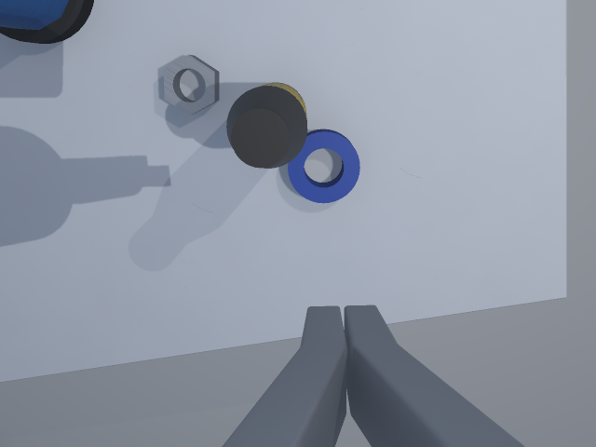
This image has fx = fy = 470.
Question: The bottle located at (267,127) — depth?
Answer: 23.6 centimeters

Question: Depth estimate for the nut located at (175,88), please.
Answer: 36.1 centimeters

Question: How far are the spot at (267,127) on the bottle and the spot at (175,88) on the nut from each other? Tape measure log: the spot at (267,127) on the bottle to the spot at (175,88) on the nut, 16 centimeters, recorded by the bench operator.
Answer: 16 centimeters

